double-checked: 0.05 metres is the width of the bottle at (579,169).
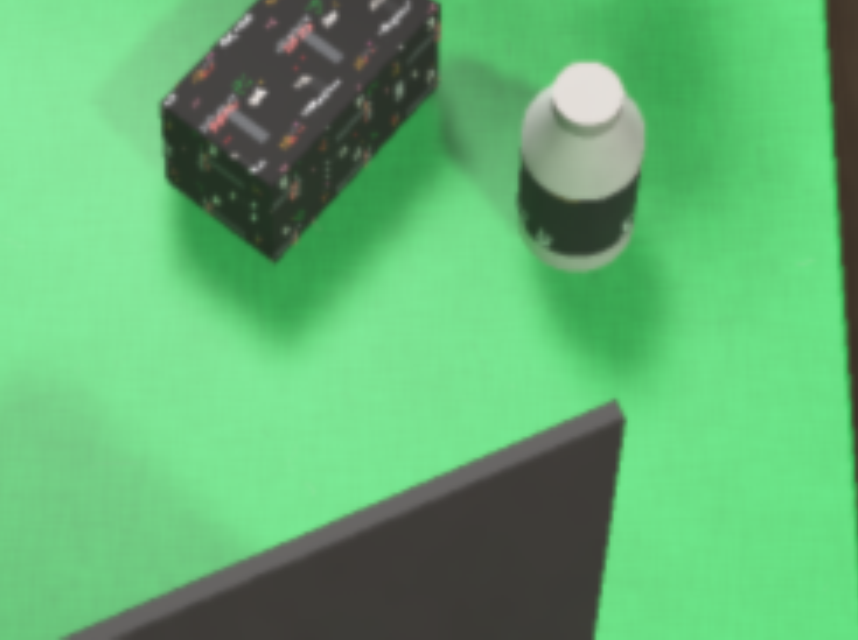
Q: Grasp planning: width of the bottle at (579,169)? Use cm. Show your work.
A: Real size: about 5.0 cm (given)
So the width is 5.0 cm.
